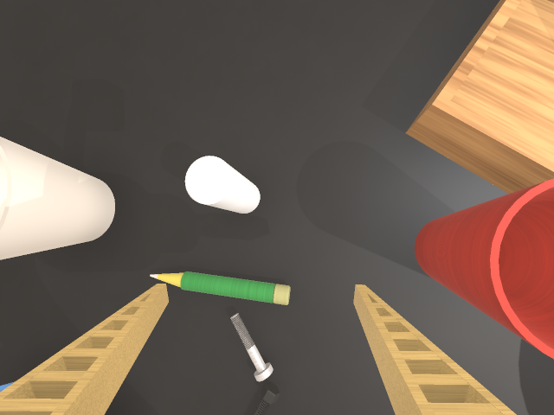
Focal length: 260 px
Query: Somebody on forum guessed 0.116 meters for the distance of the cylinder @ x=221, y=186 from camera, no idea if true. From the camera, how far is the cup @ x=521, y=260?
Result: 0.166 meters
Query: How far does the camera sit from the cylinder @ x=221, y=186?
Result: 0.152 meters
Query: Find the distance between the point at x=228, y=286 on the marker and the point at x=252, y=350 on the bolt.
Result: 0.054 meters
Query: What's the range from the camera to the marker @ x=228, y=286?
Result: 0.211 meters
